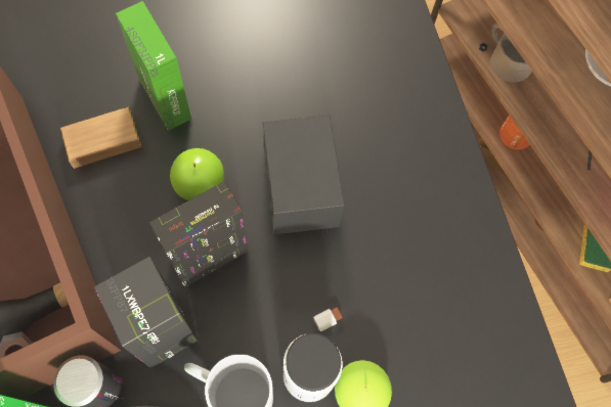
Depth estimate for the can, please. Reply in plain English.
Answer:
Roughly 80.5cm from the viewpoint.
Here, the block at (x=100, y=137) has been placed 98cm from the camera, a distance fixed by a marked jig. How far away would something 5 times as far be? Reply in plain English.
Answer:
That would be 490cm.
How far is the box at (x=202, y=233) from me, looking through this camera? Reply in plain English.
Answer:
The depth is 78.6cm.
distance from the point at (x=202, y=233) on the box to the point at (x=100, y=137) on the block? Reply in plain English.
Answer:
Straight line: 26.7cm.
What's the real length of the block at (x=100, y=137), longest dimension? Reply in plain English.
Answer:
9.4cm end to end.
